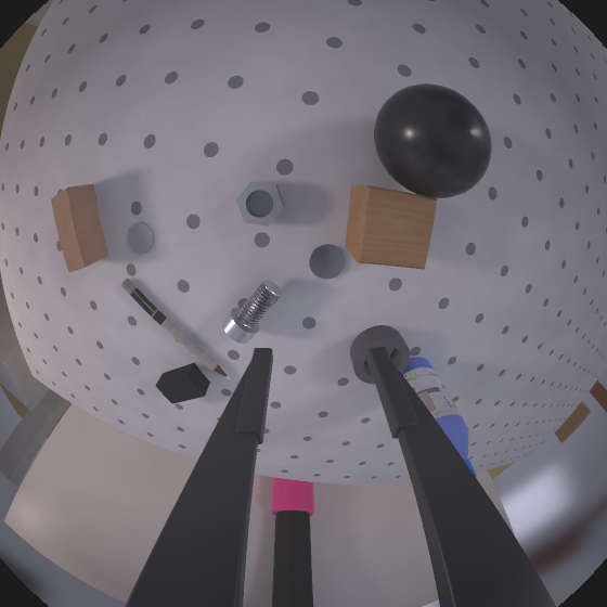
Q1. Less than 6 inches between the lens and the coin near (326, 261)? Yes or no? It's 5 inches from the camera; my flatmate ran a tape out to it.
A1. Yes

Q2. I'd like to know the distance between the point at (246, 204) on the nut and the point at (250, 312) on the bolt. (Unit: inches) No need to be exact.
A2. About 2 inches

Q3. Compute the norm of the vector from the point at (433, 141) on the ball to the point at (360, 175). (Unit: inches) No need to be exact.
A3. About 2 inches

